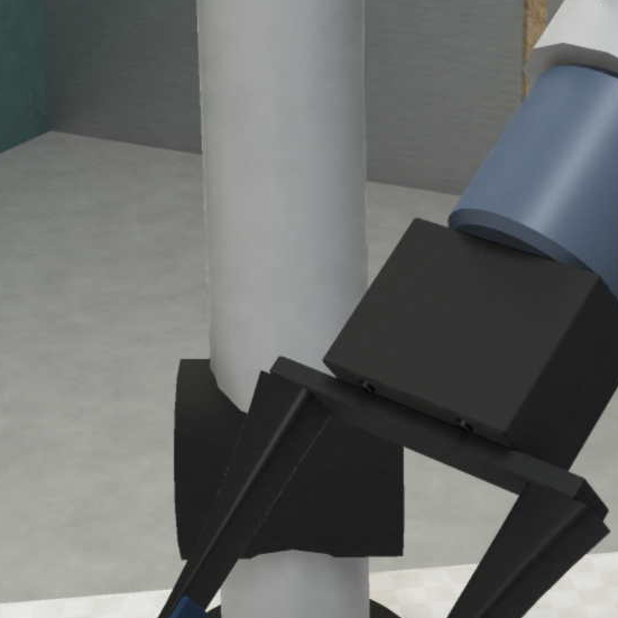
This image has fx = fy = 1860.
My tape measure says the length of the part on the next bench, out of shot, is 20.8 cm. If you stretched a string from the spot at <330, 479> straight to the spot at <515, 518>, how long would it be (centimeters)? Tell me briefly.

Estimated: 30.9 cm.

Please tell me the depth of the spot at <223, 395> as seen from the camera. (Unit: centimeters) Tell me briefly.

Its depth is about 77.2 cm.

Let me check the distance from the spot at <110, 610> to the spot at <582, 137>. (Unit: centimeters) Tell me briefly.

Close to 52.1 cm.

